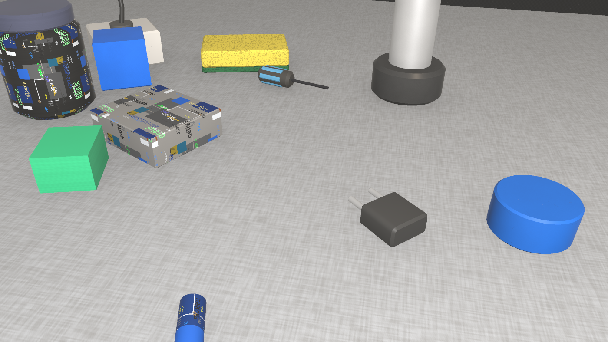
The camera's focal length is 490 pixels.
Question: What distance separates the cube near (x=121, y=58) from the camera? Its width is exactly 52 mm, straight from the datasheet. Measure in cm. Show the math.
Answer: Actual span ≈ 5.2 cm (as stated)
Opposite edges: (95, 61), (146, 53)
Span in pixels = √((146 - 95)² + (61 - 53)²) = 52 px
Distance = focal length · actual span / span in pixels = 490 · 5.2 / 52 = 49.0 cm
